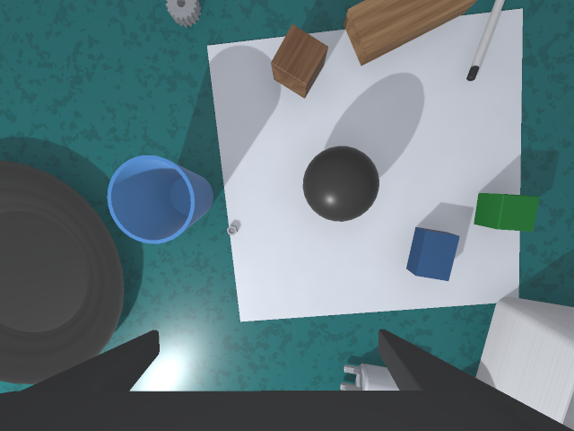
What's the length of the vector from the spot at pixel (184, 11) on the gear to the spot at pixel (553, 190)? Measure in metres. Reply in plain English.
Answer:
About 0.407 meters, straight-line.
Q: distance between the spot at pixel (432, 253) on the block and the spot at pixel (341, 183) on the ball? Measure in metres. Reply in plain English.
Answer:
Looks like 0.128 meters.
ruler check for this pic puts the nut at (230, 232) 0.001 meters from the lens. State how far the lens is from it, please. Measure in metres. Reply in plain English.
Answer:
It looks closer to 0.272 meters, so I'd double-check that 0.001 meters.
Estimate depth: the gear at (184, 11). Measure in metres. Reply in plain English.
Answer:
0.24 meters or so.
